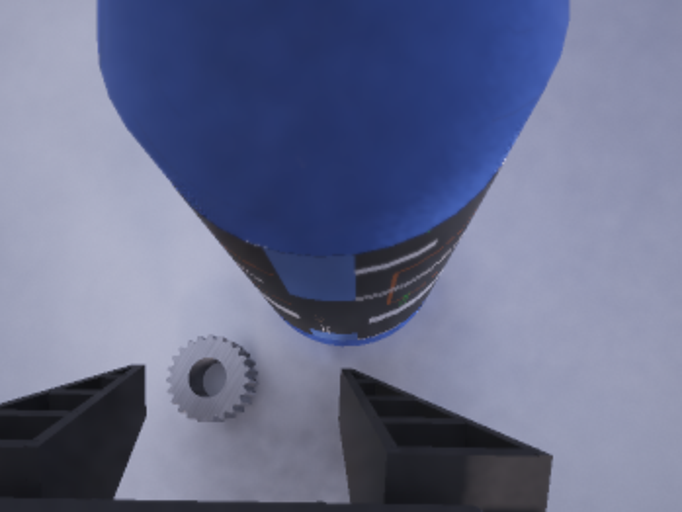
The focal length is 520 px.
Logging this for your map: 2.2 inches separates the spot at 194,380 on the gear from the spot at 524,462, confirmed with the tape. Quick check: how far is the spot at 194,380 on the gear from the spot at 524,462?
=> 2.2 inches.
